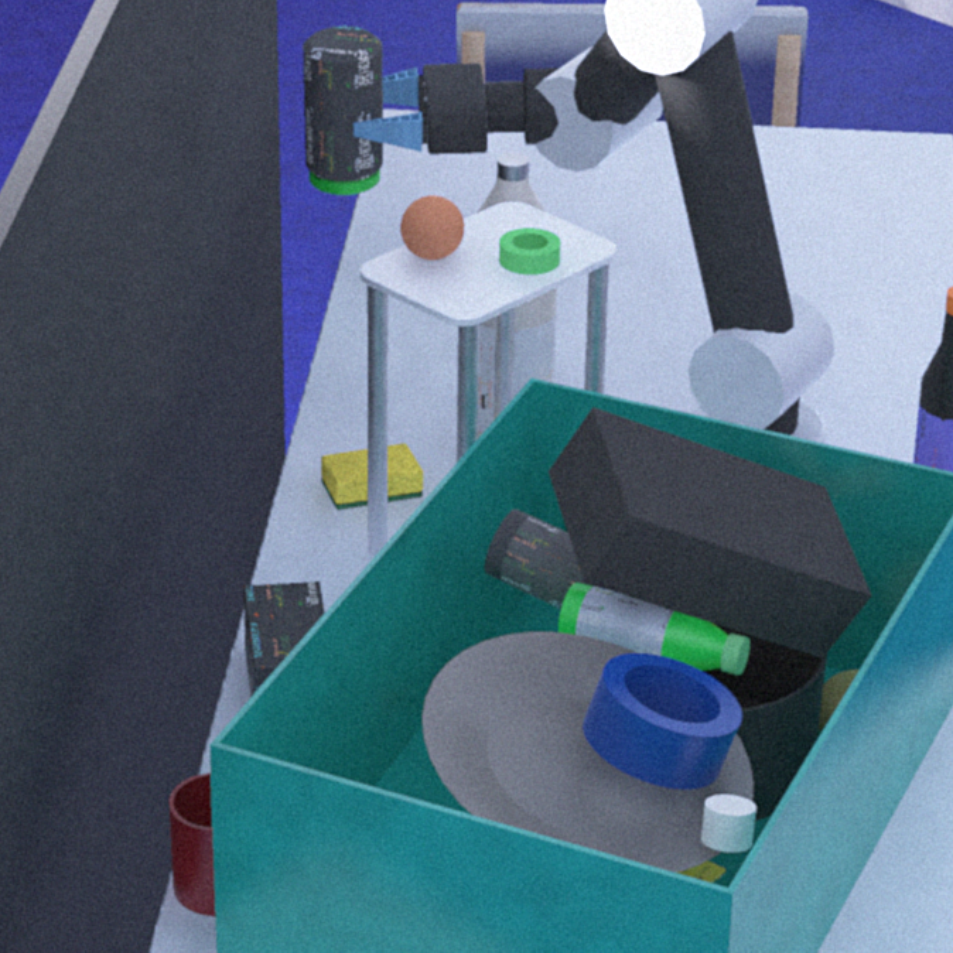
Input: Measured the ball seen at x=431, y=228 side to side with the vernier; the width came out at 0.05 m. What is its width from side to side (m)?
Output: 0.05 m.
